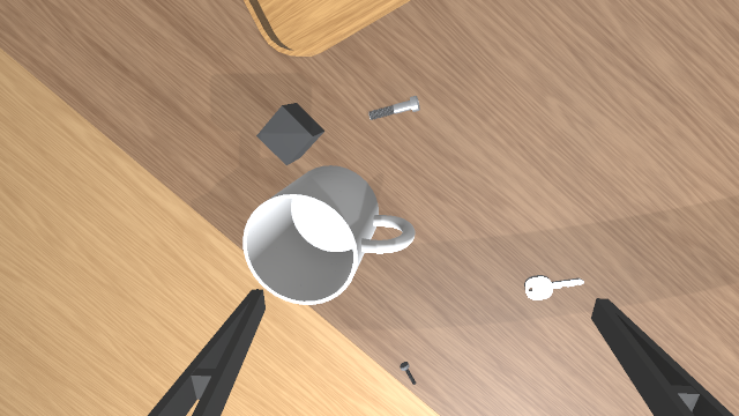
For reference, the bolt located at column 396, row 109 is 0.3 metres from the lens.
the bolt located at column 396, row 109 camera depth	0.3 metres.
